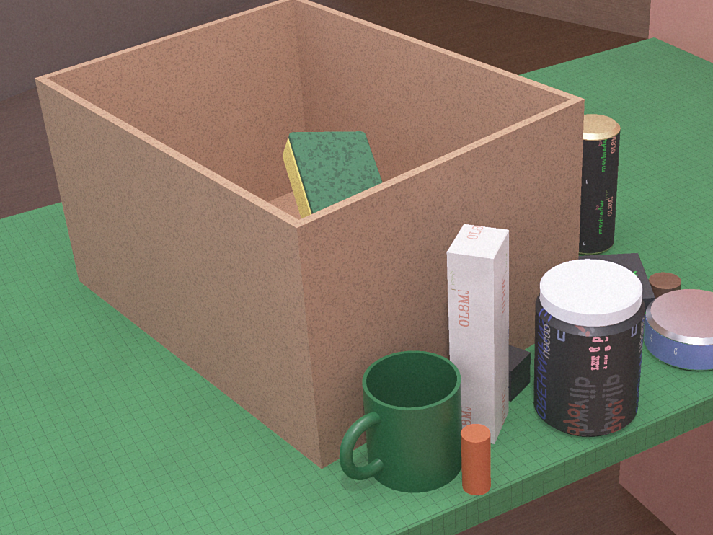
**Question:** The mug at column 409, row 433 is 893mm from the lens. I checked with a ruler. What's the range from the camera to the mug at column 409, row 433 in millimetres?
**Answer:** 893mm

